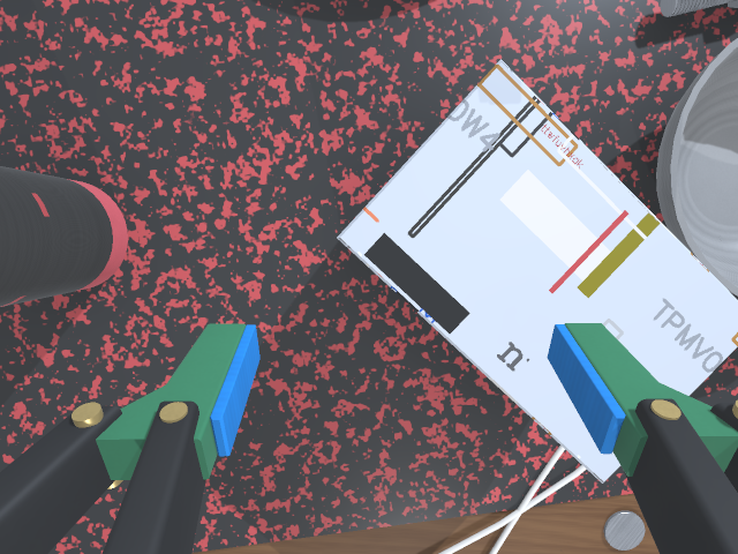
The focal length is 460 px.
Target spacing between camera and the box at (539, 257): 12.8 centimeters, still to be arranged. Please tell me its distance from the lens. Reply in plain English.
Seen from the camera, the box at (539, 257) lies at a depth of 14.9 centimeters.
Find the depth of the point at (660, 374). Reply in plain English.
The camera is separated from the point at (660, 374) by 15.4 centimeters.
